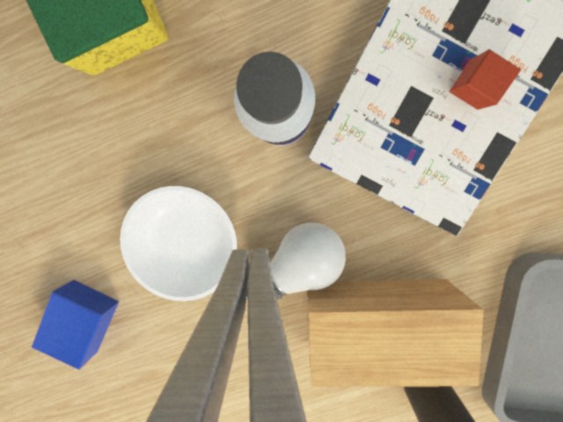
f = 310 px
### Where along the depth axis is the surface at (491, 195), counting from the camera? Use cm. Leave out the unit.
24

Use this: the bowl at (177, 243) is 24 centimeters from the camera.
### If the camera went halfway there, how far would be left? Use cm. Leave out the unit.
12

